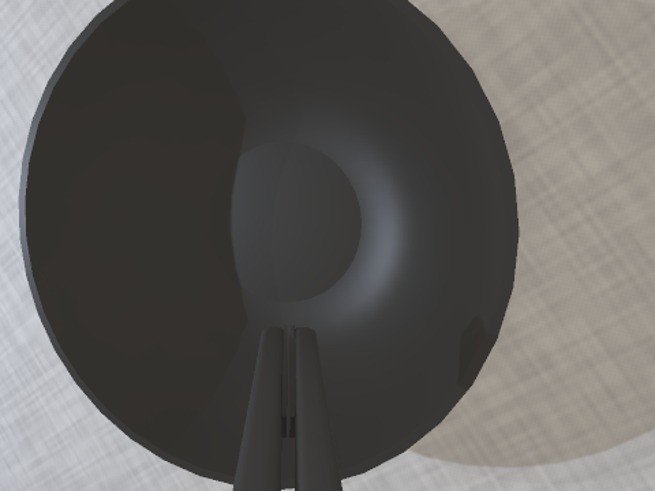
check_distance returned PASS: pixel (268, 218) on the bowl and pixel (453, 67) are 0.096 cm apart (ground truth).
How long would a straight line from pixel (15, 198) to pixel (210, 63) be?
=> Somewhere around 0.135 meters.
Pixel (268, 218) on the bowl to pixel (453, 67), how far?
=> It looks closer to 0.096 meters, so I'd double-check that 0.096 cm.
